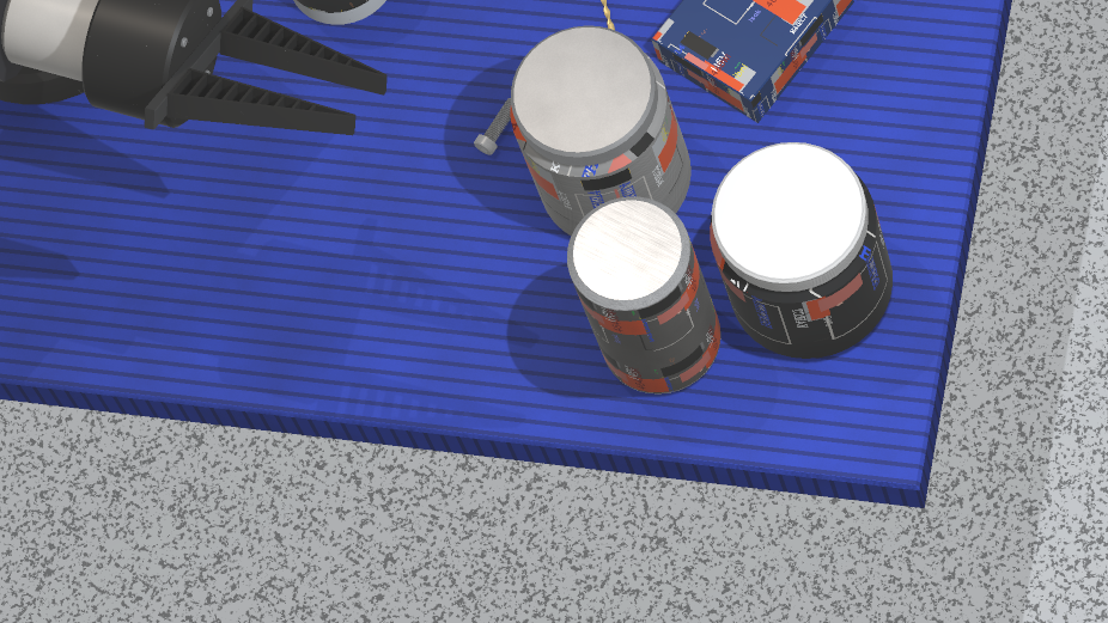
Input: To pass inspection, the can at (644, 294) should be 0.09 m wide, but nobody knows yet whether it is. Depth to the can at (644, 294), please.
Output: Roughly 2.83 m.
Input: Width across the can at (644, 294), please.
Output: It's about 0.06 m across.
